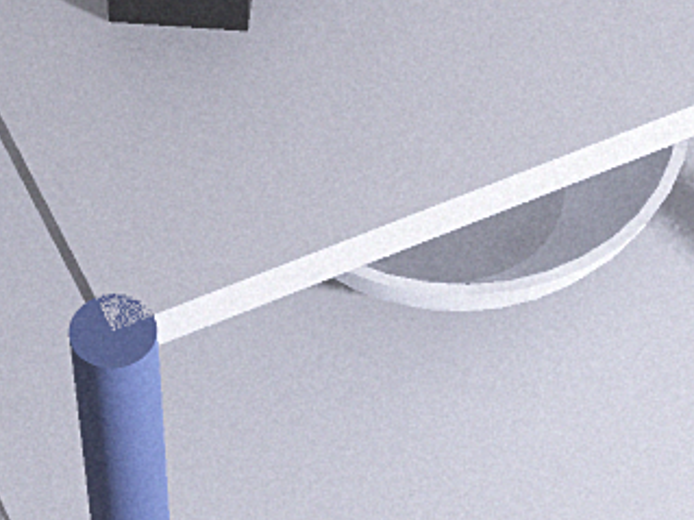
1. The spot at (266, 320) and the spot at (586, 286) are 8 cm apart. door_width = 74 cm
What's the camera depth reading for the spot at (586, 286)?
65 cm.
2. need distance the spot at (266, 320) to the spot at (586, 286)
8 cm.
